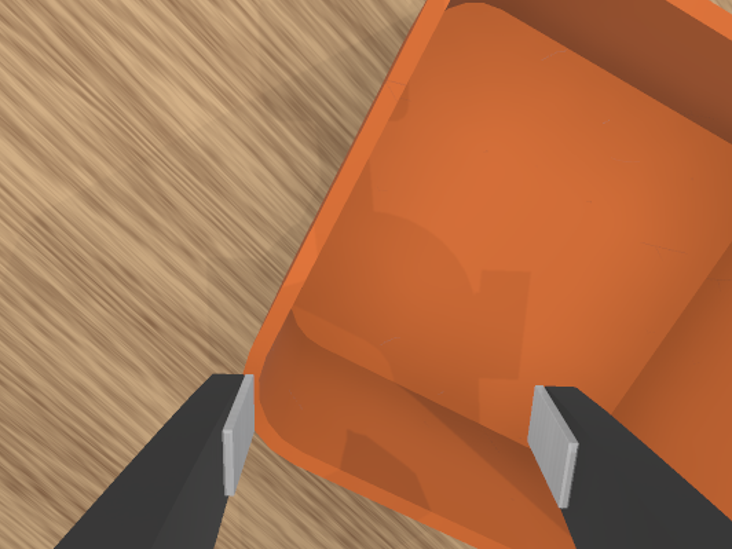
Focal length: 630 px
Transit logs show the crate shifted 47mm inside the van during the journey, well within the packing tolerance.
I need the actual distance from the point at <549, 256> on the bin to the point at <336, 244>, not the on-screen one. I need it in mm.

72

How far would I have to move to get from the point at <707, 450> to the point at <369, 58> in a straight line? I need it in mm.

153

